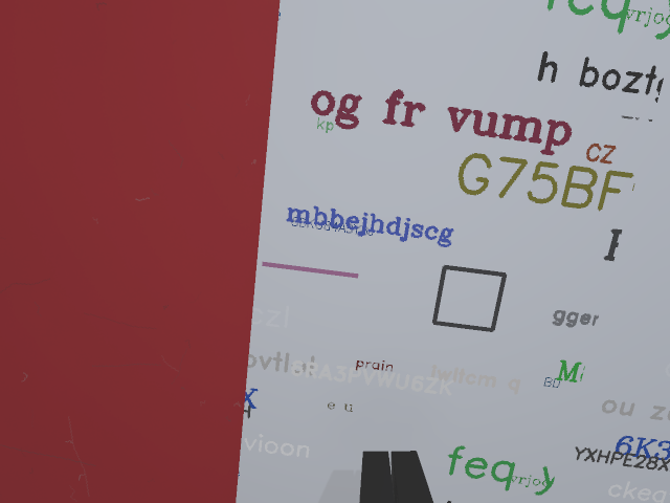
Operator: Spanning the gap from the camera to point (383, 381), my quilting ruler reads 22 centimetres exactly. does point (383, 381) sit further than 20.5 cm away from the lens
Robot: Yes.
